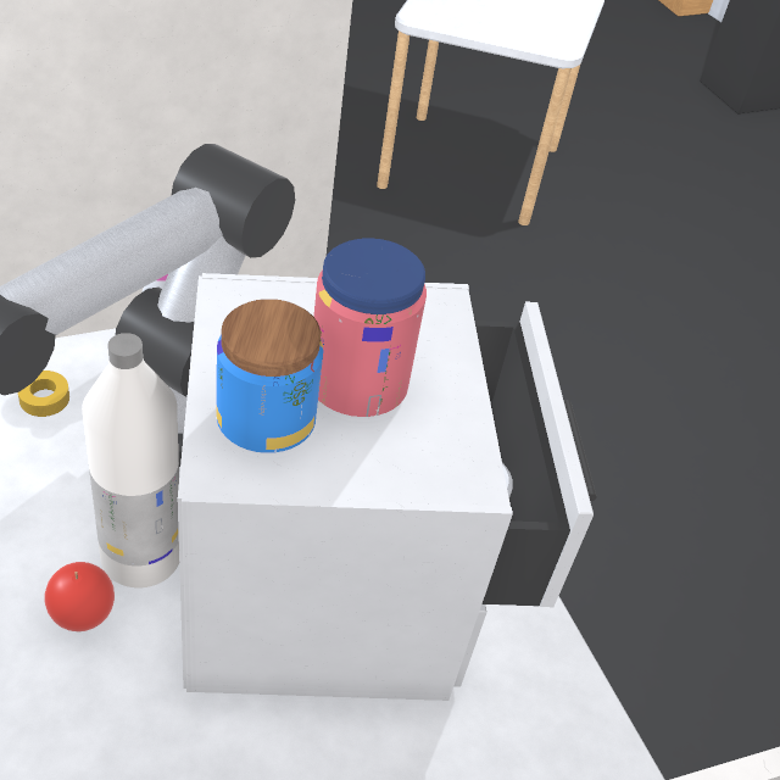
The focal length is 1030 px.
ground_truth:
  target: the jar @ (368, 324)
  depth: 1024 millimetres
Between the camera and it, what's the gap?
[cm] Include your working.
Depth = 102.4 cm (given)
Answer: 102.4 cm
